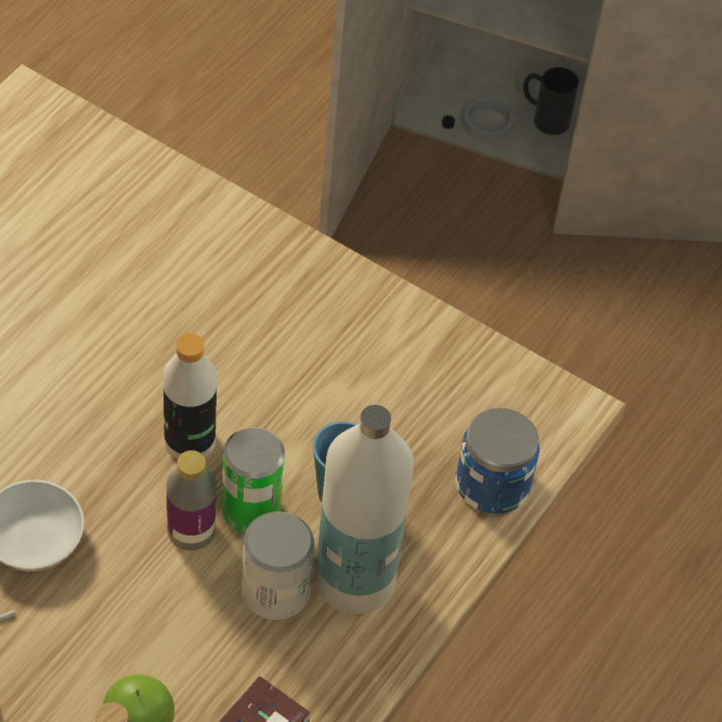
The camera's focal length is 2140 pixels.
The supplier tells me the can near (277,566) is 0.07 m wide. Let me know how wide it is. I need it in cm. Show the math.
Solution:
True size = 7.0 cm (your figure)
So the width is 7.0 cm.
